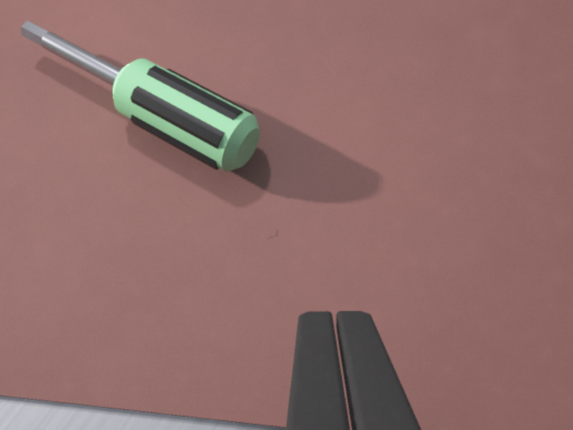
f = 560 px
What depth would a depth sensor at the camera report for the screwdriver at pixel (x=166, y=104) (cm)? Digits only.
17

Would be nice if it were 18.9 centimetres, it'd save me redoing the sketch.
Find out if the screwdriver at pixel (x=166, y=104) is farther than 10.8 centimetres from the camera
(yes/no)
yes

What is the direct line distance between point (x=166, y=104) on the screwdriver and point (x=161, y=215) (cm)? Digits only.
3.4

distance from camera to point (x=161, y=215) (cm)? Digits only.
17.6

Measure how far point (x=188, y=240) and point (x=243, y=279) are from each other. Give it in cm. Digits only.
2.1

